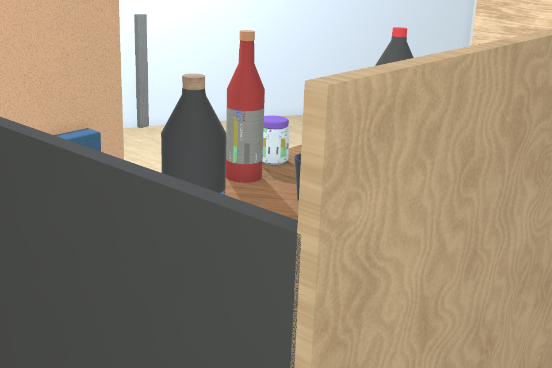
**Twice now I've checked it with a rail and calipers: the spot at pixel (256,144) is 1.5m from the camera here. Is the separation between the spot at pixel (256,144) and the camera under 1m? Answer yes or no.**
no

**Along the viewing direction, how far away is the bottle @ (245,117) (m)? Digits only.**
1.5

